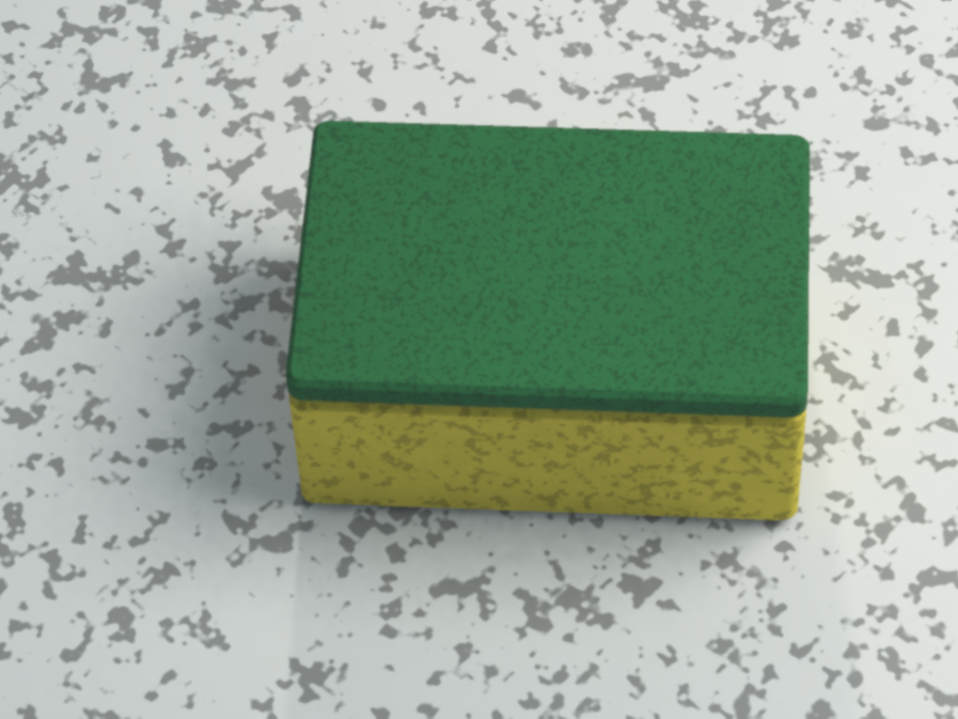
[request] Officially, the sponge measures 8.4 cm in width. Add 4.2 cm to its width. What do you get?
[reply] 12.6 cm
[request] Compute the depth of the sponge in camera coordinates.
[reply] 55.6 cm
